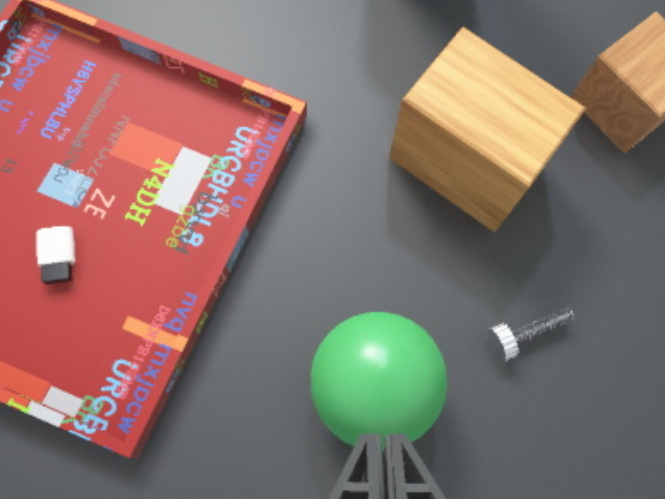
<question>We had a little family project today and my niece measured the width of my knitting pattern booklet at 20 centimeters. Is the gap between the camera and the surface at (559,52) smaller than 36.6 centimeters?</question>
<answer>no</answer>
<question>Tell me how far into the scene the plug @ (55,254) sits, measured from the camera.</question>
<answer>37.5 centimeters</answer>
